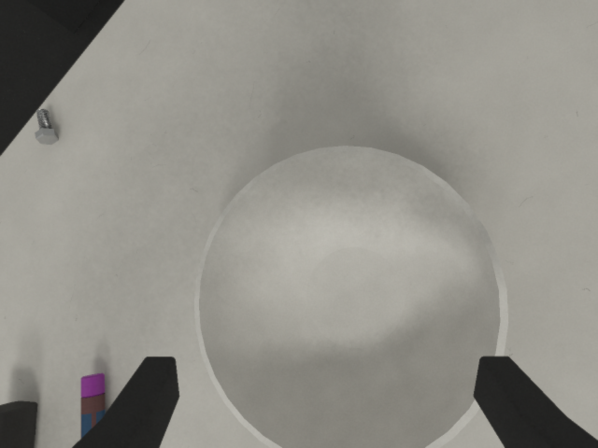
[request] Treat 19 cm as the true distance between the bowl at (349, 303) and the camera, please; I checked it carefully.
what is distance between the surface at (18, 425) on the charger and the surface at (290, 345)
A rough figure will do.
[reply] Roughly 18 cm.
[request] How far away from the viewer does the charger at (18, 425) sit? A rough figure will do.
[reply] Roughly 24 cm.
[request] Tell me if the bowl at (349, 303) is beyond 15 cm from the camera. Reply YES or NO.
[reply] YES.
